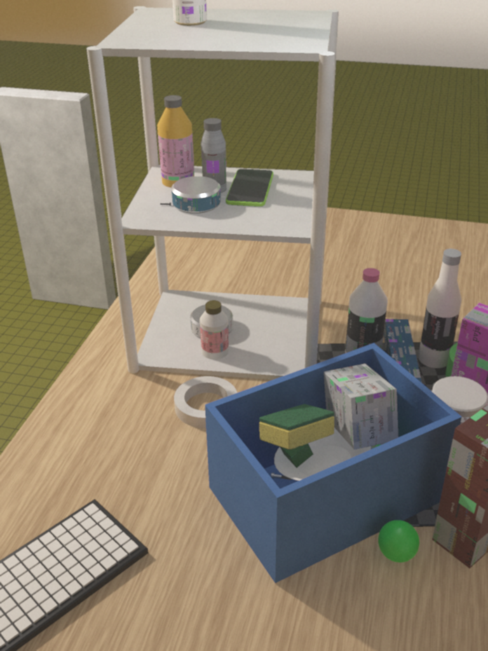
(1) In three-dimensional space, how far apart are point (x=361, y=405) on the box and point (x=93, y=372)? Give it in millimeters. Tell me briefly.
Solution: ~577 mm
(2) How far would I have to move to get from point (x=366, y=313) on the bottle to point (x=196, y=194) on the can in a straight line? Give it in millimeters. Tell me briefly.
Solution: About 371 mm apart.
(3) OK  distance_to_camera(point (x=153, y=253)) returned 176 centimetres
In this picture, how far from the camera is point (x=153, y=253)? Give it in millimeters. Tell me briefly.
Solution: 1760 mm, as you mentioned.
